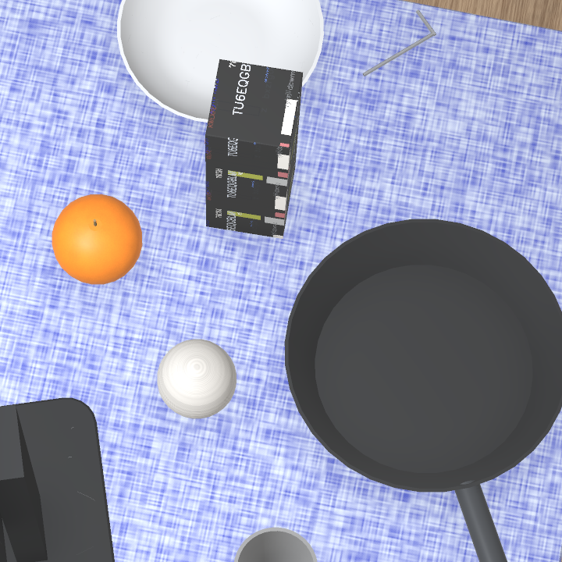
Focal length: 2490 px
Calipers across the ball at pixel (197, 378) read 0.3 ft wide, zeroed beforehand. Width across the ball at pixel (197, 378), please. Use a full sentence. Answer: The width across the ball at pixel (197, 378) works out to 0.3 ft.
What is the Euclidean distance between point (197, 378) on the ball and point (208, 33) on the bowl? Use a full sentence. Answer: A straight line from point (197, 378) on the ball to point (208, 33) on the bowl would be 1.6 ft long.
